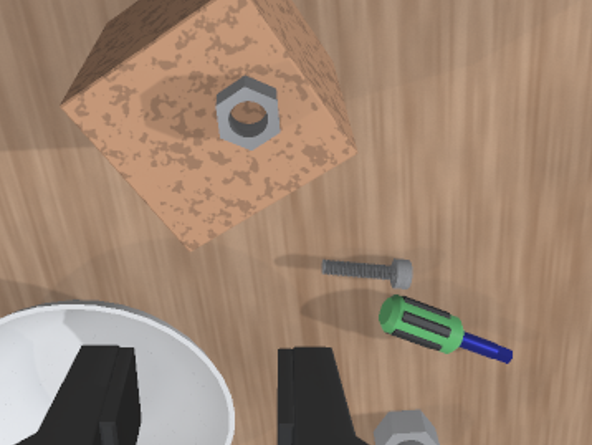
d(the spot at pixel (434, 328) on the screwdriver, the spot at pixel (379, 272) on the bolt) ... 0.042 m
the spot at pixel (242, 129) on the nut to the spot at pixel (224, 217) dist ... 0.038 m
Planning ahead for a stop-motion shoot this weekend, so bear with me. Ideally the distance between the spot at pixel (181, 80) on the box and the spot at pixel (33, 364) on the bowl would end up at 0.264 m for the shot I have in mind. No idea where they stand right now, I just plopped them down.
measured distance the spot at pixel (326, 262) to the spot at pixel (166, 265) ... 0.083 m
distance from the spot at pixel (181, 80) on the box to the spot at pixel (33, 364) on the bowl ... 0.242 m
